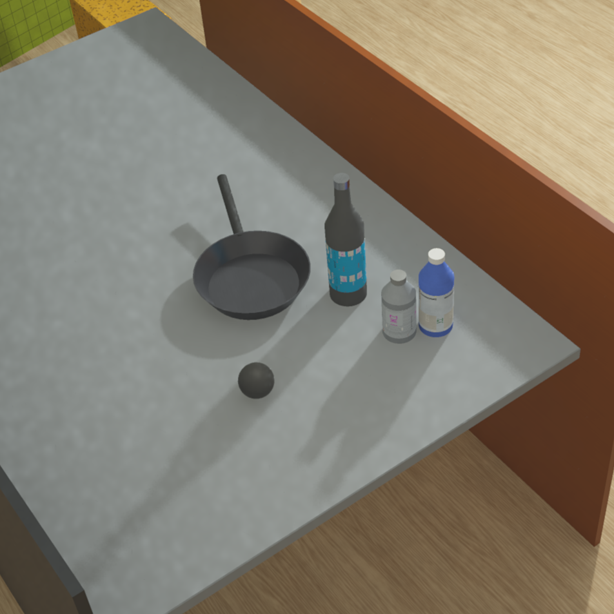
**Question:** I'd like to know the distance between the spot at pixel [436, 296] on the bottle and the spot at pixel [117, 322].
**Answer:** 0.65 meters

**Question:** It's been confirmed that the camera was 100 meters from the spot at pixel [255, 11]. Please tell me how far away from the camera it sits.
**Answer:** About 3.08 meters, going by the photo. Is 100 meters a typo?

